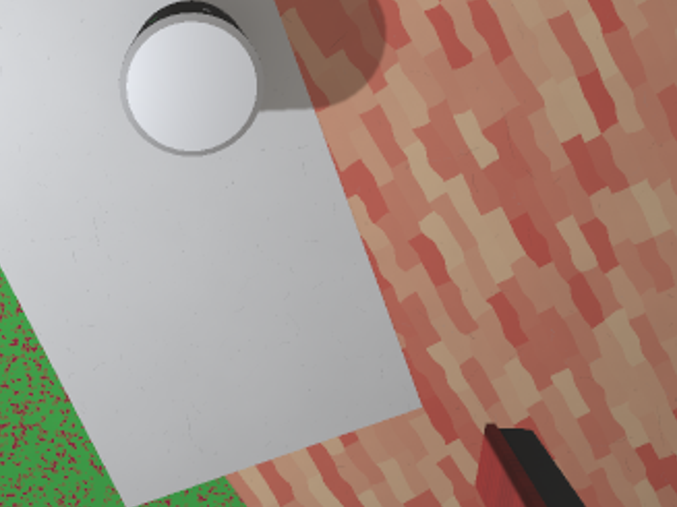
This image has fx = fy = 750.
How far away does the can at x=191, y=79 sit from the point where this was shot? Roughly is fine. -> ~14 in
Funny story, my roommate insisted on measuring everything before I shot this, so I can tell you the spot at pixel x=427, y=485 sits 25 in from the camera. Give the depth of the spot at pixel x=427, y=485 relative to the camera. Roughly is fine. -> 25 in
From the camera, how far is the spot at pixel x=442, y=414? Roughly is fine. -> ~24 in
